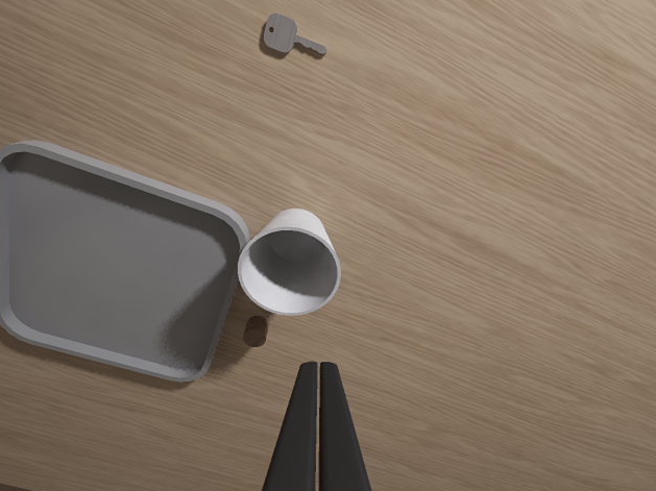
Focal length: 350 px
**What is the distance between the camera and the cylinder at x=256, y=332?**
The camera depth at the cylinder at x=256, y=332 is 39.3cm.

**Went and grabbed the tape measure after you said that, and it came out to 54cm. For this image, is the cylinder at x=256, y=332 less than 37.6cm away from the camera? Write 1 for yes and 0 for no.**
0

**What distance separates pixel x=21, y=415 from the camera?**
Measured from the camera, pixel x=21, y=415 is 66.9cm away.

